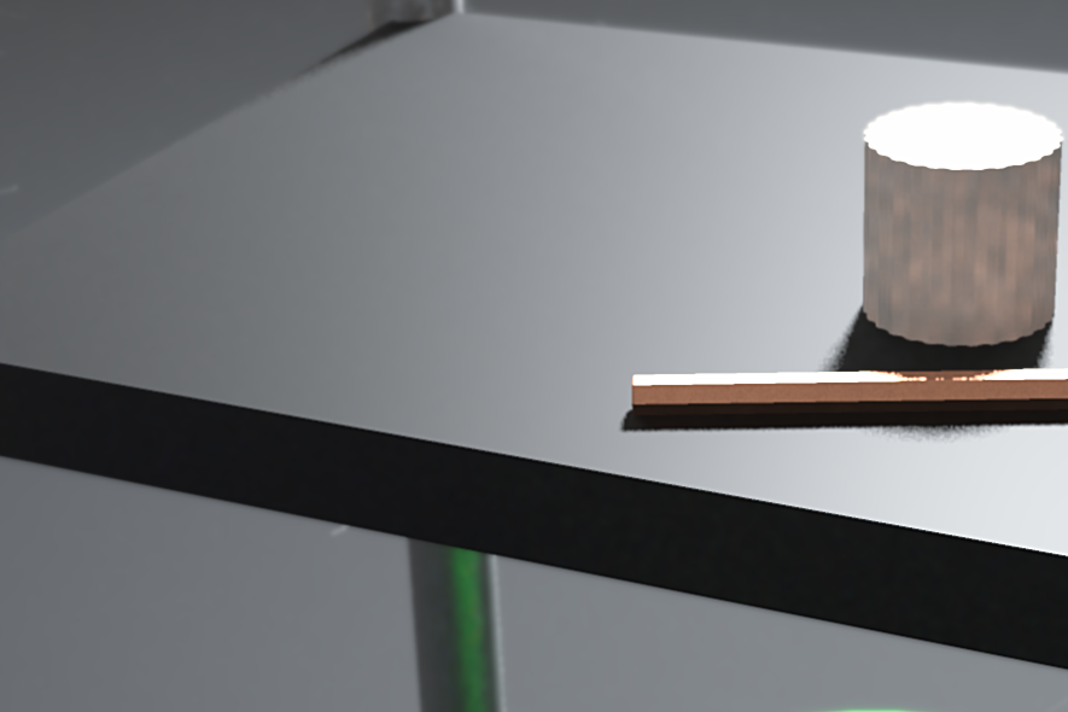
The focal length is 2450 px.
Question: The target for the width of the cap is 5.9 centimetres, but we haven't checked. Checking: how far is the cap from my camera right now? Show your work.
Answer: Physical size: about 2.5 cm
Endpoints: (864, 224), (1057, 226)
Apparent size = sqrt((1057 - 864)^2 + (226 - 224)^2) = 193 px
Distance from the camera = focal length * physical size / apparent size = 2450 * 2.5 / 193 = 31.7 cm
